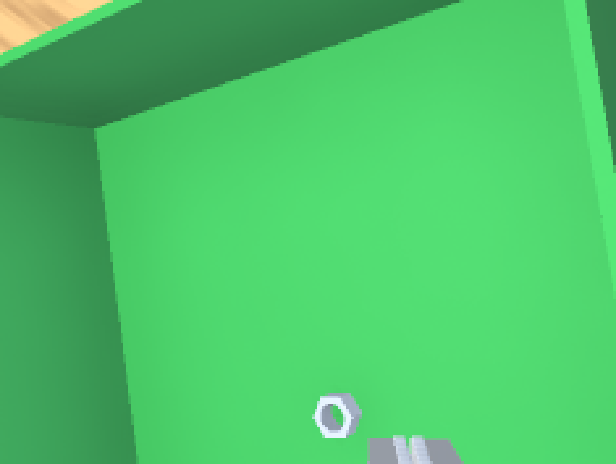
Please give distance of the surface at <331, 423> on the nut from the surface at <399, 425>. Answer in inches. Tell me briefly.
~0.7 inches

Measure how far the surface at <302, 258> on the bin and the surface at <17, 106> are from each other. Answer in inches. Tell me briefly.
roughly 3.3 inches

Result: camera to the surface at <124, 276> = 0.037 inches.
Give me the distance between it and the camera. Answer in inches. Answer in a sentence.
Roughly 8.3 inches. The 0.037 inches figure must have the wrong number or unit.

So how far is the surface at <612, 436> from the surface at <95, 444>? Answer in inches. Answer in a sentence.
It's about 5.4 inches.

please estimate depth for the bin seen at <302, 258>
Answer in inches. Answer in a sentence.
It's roughly 6.9 inches from the lens.

